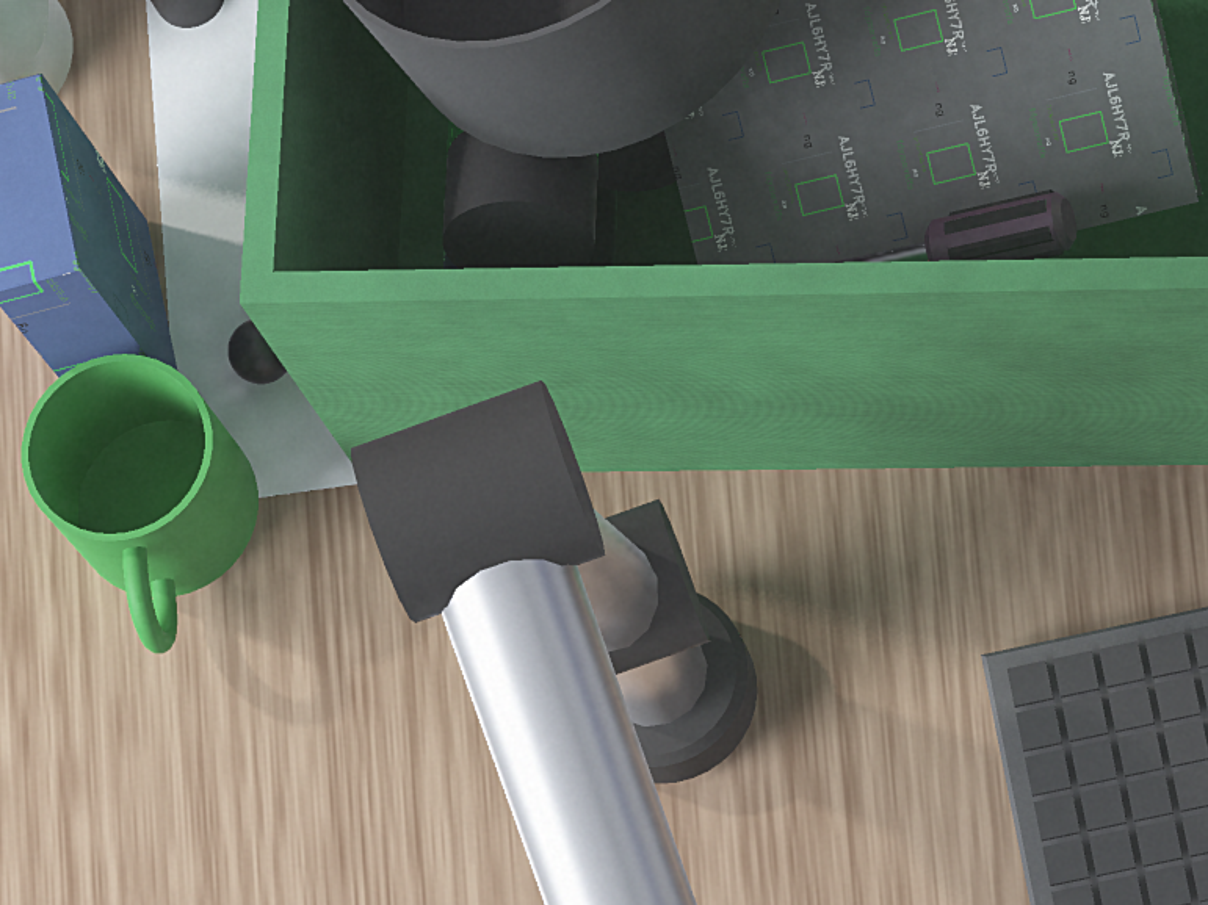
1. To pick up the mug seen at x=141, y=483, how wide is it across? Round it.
The mug seen at x=141, y=483 measures 0.1 metres across.
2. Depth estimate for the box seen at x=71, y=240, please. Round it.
The z-distance from the camera to the box seen at x=71, y=240 is 2.2 metres.
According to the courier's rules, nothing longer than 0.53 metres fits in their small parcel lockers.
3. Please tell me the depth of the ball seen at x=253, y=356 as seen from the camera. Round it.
Seen from the camera, the ball seen at x=253, y=356 lies at a depth of 2.4 metres.
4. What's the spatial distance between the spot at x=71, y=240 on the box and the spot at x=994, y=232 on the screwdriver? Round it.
A string stretched from the spot at x=71, y=240 on the box to the spot at x=994, y=232 on the screwdriver would measure 0.4 metres.
